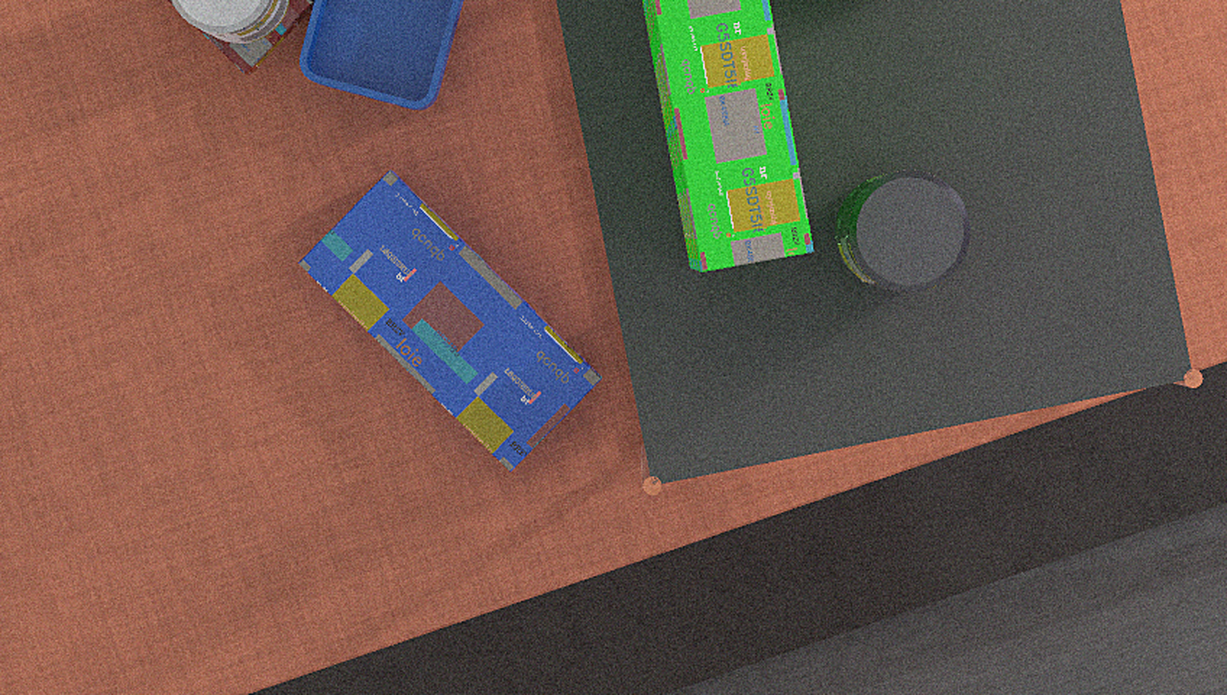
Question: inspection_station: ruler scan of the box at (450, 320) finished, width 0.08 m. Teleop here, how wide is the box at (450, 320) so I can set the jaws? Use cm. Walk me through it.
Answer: Real size = 8.0 cm (from the question)
Answer: 8.0 cm
